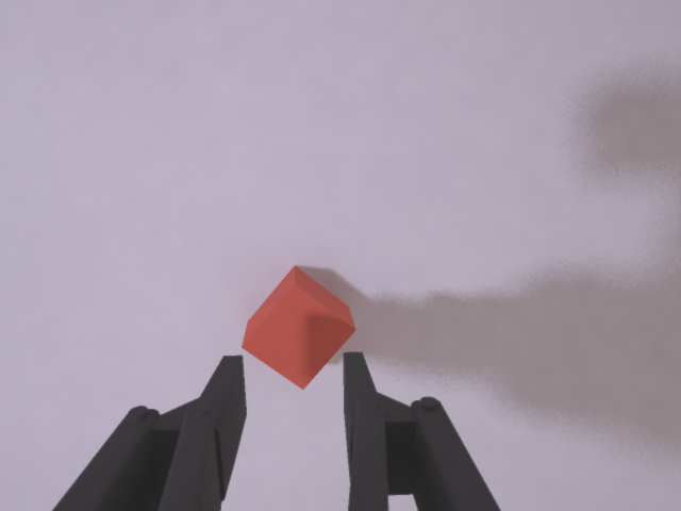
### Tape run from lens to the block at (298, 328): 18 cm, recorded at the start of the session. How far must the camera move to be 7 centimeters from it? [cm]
11 centimeters

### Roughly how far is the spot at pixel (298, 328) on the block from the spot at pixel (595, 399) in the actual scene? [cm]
15.7 centimeters

